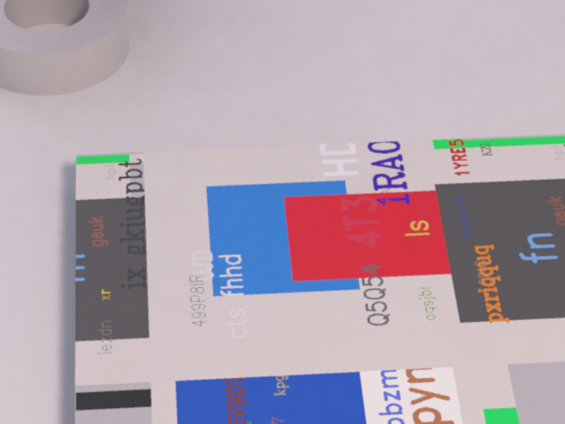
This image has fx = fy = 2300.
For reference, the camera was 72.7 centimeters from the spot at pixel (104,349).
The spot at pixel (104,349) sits 72.7 centimeters from the camera.
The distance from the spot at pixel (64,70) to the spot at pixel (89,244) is 10.6 centimeters.
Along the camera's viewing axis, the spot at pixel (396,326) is 73.5 centimeters out.
